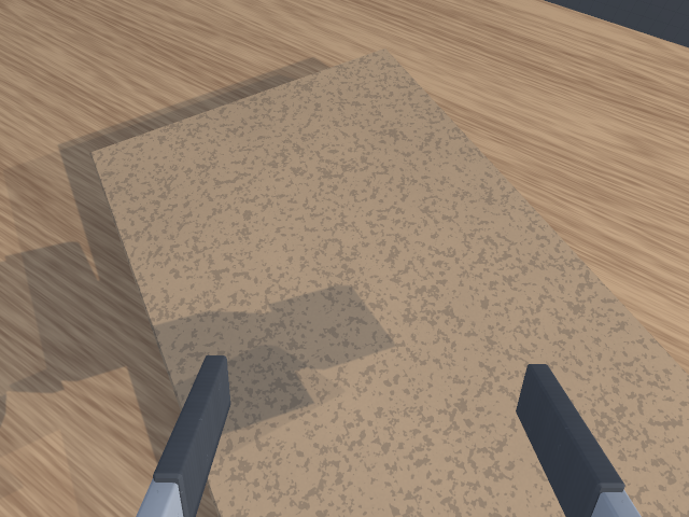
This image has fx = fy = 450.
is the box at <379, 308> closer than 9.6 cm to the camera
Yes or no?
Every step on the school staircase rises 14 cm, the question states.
No.
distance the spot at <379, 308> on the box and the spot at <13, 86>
24.1 cm.
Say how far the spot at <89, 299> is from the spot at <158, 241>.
4.9 cm.
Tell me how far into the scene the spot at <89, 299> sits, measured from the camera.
18.3 cm.
